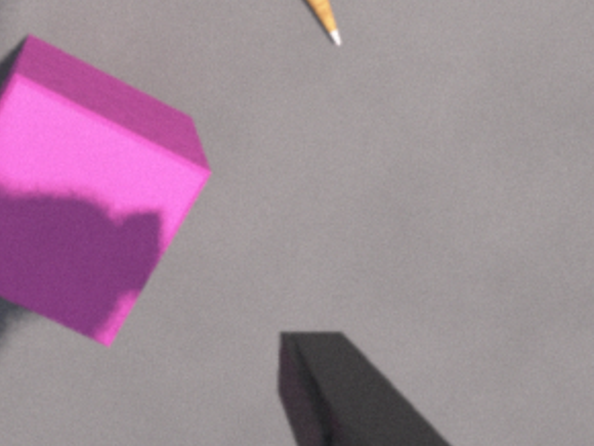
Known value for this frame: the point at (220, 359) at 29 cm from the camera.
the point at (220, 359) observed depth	29 cm
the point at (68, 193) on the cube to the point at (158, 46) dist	5.9 cm
